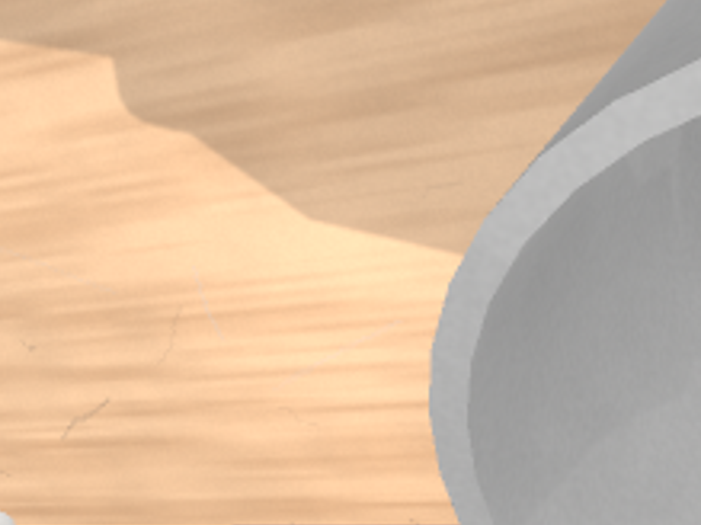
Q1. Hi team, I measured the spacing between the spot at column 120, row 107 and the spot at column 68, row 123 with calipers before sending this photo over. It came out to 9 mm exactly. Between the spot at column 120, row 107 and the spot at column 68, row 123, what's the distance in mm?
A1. Measured point to point, the spot at column 120, row 107 and the spot at column 68, row 123 are 9 mm apart.

